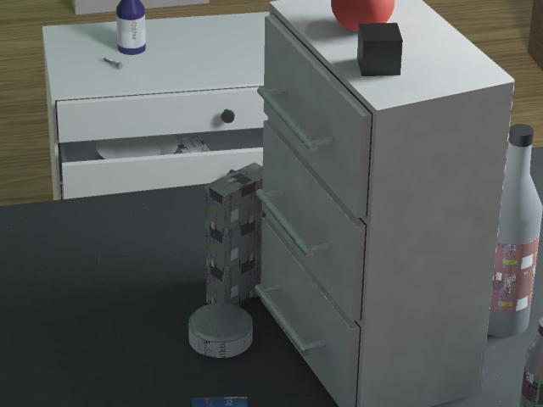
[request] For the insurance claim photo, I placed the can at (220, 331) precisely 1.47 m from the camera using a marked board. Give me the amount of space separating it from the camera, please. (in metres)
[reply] 1.47 m.
